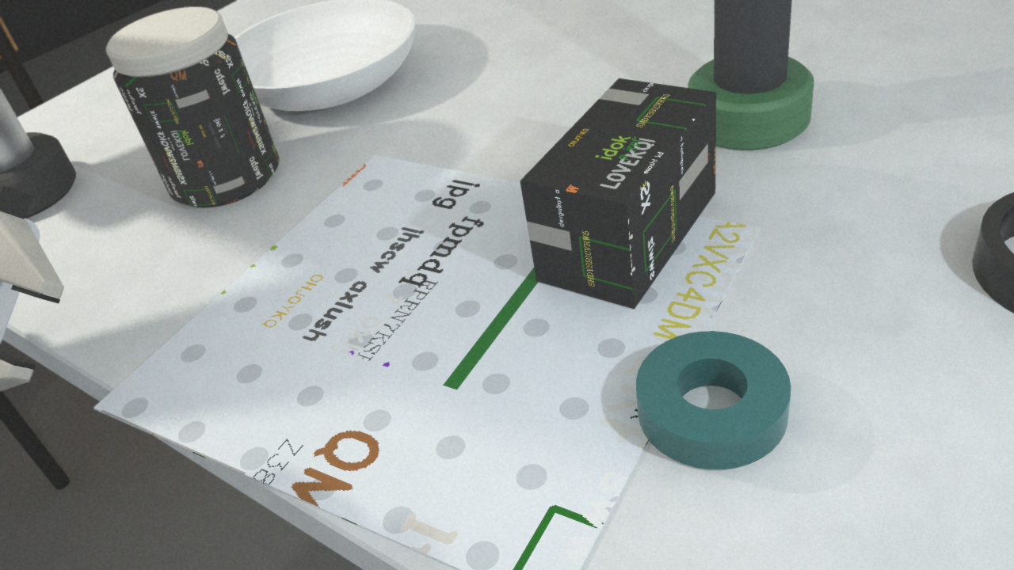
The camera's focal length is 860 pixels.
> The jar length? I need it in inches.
5.4
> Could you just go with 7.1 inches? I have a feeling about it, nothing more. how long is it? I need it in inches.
5.4
